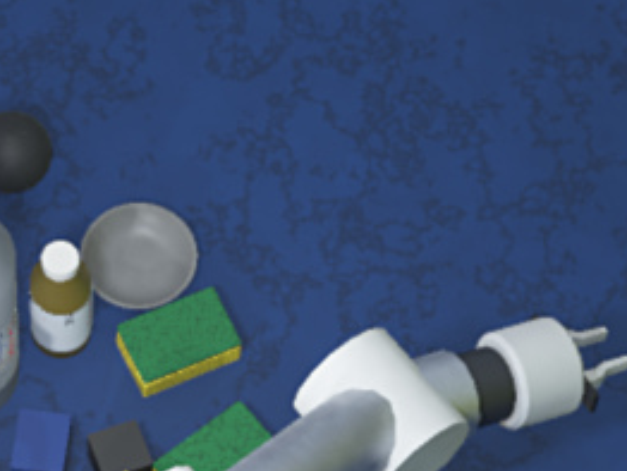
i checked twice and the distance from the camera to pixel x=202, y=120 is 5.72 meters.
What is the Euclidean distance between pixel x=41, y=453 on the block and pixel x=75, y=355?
I get 0.16 meters.

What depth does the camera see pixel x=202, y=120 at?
Based on your figure, 5.72 meters.

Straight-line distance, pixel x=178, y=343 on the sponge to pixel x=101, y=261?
I get 0.14 meters.

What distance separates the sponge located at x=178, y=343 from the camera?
It's 5.56 meters away.

